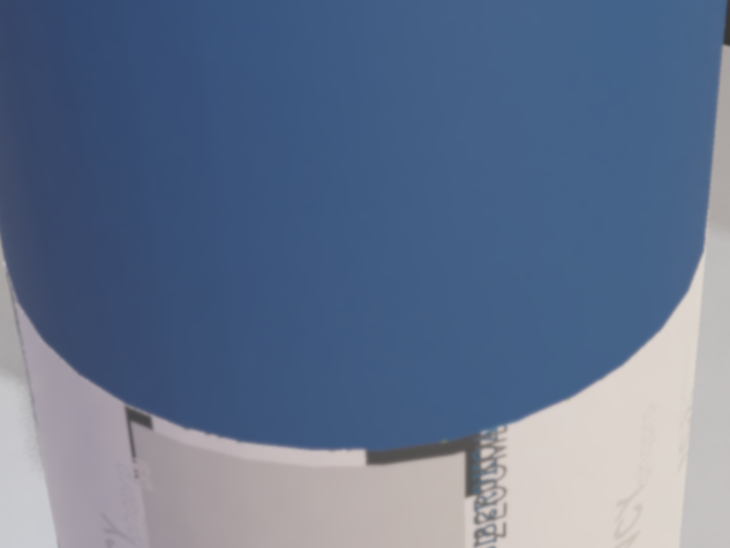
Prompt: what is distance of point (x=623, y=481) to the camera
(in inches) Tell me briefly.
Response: Relative to the camera, point (x=623, y=481) sits at a depth of 9.7 inches.

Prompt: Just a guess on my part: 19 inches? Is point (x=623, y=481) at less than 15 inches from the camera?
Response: yes

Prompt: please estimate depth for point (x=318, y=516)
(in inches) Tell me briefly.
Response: Measured from the camera, point (x=318, y=516) is 9.1 inches away.

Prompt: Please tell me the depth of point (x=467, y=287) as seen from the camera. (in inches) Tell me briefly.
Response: The camera is separated from point (x=467, y=287) by 8.3 inches.

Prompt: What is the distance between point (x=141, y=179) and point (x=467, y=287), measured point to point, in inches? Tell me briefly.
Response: The segment joining point (x=141, y=179) and point (x=467, y=287) has a length of 1.4 inches.

